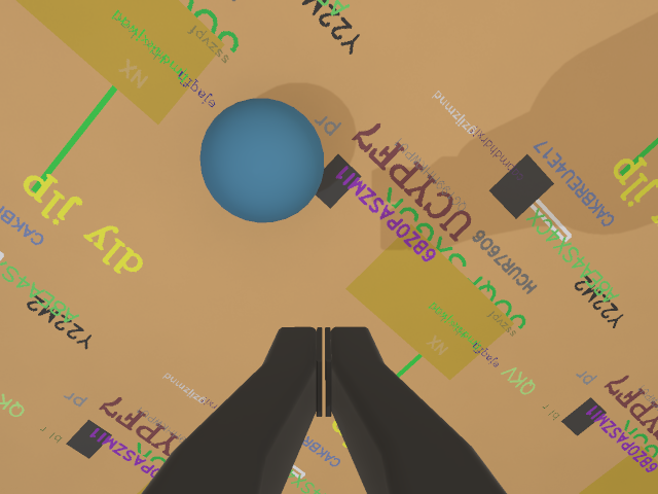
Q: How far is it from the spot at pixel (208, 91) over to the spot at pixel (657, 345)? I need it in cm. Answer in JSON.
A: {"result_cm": 21.1}
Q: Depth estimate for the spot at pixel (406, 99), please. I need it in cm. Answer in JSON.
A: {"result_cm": 17.1}
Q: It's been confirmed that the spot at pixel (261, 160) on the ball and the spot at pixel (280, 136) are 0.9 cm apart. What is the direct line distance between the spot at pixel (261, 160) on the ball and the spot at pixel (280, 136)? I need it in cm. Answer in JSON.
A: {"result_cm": 0.9}
